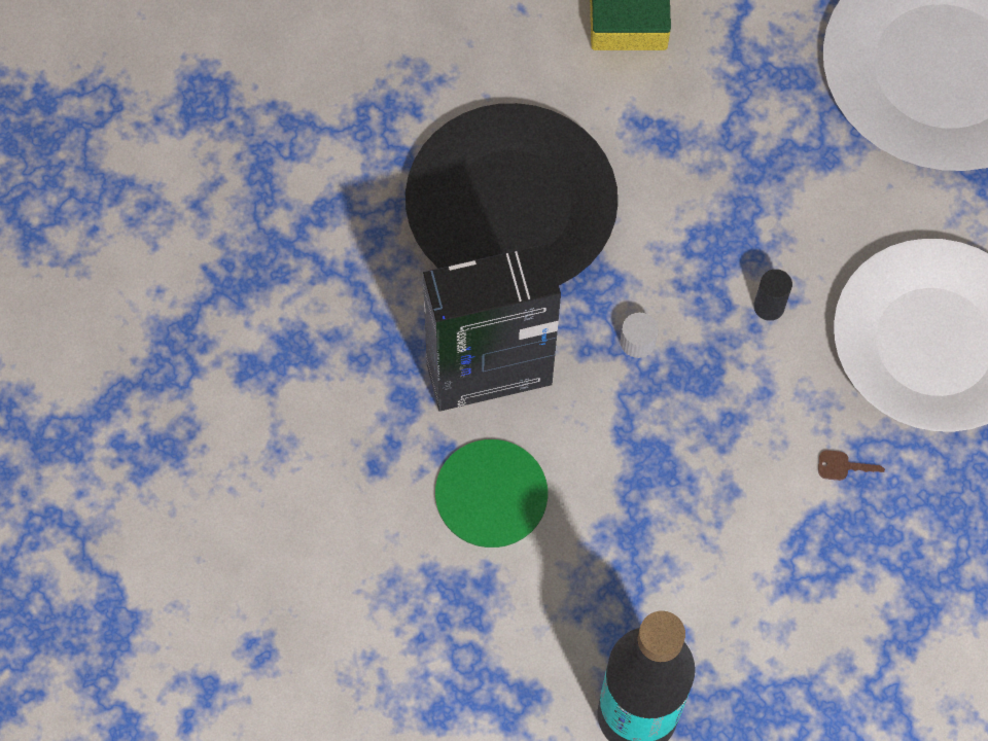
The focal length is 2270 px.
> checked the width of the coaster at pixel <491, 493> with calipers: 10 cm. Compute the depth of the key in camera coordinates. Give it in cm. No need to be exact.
205 cm
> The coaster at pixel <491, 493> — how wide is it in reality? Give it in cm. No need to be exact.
10 cm
